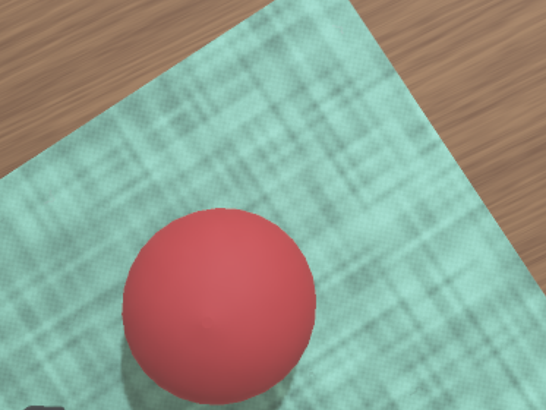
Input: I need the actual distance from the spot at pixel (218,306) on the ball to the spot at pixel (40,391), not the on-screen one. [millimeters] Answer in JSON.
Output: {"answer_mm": 111}
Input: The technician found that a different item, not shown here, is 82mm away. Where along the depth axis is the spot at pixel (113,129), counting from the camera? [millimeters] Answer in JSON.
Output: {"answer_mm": 311}
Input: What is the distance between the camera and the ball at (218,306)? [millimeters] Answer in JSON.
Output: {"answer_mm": 244}
